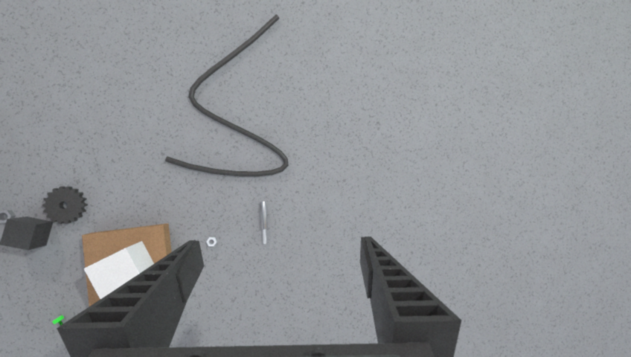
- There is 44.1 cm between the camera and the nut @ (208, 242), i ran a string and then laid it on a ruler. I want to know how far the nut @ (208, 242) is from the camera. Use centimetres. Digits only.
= 44.1
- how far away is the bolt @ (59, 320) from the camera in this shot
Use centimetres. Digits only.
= 40.6
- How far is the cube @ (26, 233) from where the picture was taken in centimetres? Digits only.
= 38.5
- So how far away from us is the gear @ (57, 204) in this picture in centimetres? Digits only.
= 41.2
